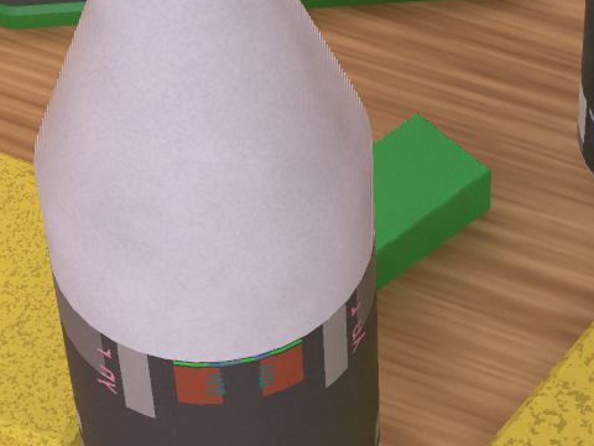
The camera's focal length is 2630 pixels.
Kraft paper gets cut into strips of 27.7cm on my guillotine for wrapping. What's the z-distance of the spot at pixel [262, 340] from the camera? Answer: about 46.1cm
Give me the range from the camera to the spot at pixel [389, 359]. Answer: about 60.5cm
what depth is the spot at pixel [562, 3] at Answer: about 67.5cm
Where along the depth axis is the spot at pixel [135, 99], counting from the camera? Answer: about 43cm
